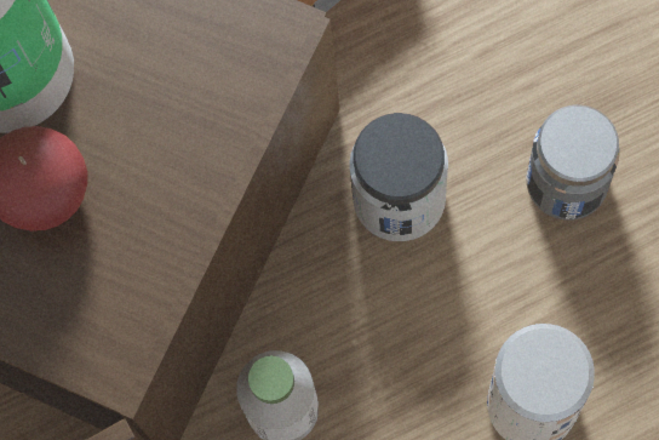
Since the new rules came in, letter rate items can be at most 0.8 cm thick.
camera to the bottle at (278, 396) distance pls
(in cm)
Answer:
113 cm
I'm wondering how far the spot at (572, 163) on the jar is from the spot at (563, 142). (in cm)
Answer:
1.6 cm
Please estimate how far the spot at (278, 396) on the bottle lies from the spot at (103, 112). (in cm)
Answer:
22.1 cm
